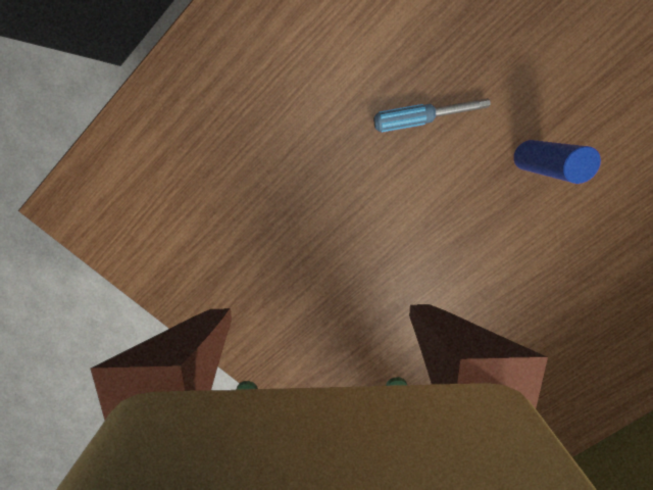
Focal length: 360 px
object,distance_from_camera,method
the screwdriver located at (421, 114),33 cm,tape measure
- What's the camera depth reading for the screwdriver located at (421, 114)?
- 33 cm
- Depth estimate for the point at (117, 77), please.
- 96.9 cm
